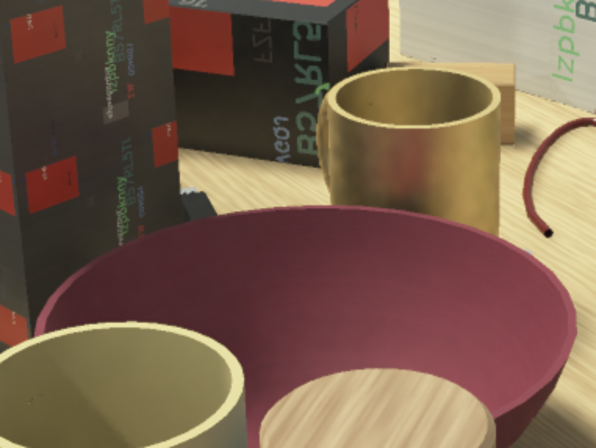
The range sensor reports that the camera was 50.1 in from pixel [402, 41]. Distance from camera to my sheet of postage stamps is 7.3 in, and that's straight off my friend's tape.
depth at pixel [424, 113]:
37.2 in
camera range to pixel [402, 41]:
50.1 in
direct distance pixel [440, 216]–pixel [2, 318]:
8.5 in
